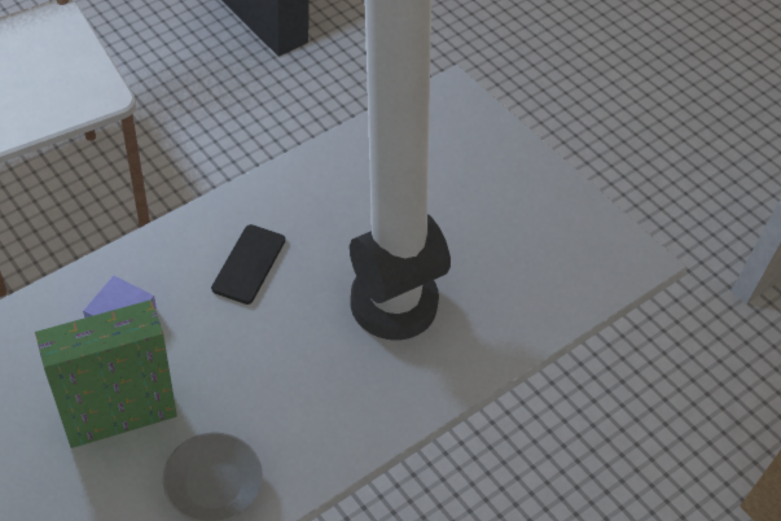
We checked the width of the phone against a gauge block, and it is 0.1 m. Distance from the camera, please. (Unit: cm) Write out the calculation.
Physical span: about 10.0 cm (your figure)
Opposite edges: (230, 254), (267, 274)
Apparent span = sqrt((267 - 230)^2 + (274 - 254)^2) = 42 px
Focal length: about 1130 px
Distance from the camera = focal length * physical span / apparent span = 1130 * 10.0 / 42 = 269.0 cm
